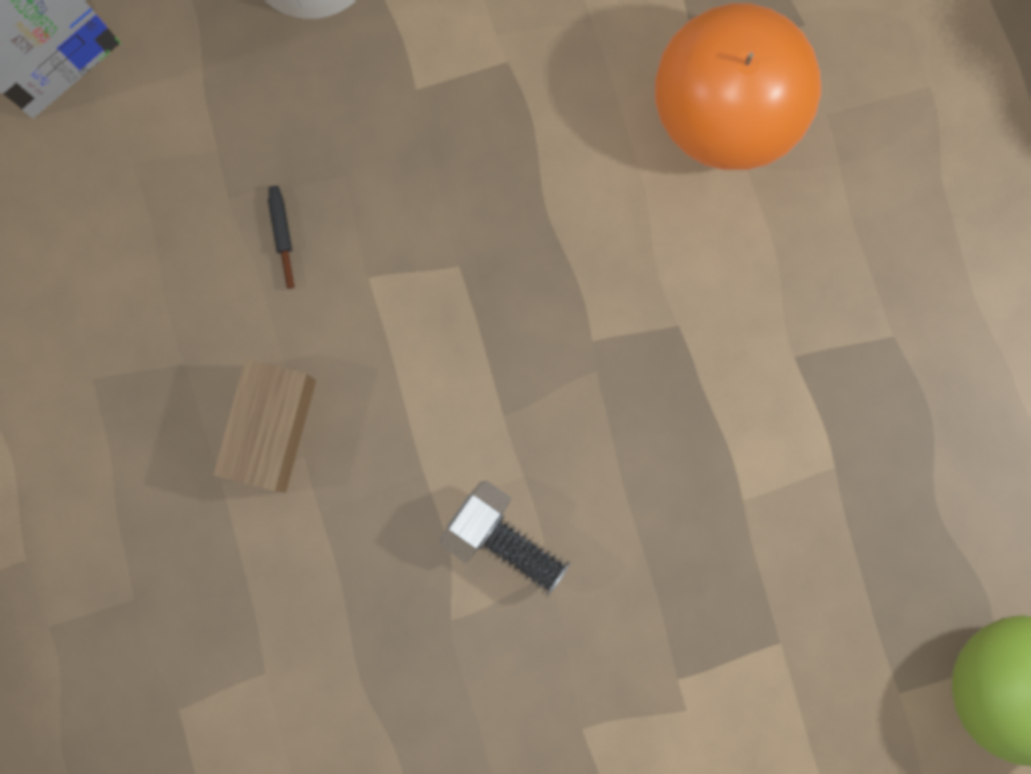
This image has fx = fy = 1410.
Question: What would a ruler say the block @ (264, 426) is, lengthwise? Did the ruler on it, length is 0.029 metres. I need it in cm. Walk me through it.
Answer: Physical size ~ 2.9 cm, as given
Answer: 2.9 cm
